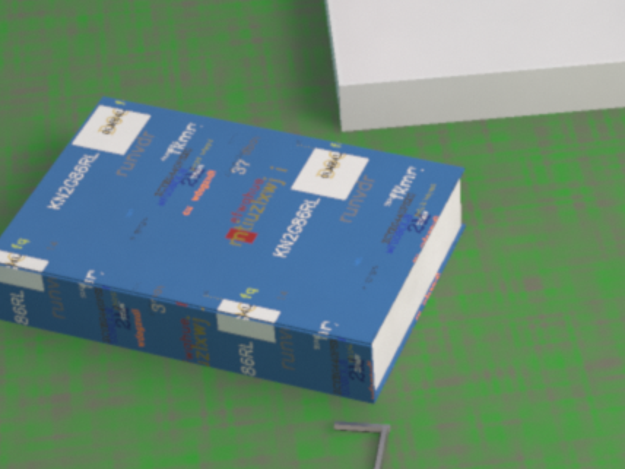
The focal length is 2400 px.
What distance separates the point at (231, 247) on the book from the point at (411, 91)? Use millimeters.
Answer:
153 mm
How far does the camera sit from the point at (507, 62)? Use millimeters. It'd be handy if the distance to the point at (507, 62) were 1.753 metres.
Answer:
1216 mm
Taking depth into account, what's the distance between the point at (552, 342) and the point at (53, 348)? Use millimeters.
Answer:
222 mm
